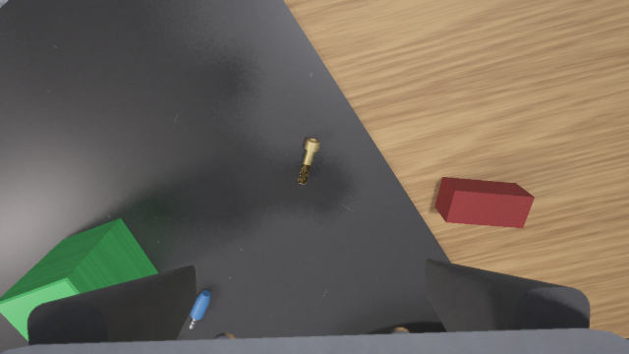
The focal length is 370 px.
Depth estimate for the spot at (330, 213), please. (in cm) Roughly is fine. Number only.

25

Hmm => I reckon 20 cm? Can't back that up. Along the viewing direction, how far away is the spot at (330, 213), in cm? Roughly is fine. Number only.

25

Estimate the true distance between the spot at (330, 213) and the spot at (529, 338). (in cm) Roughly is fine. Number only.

19

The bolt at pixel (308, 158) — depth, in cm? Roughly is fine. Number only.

23

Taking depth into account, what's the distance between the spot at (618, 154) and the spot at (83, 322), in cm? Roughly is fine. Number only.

31

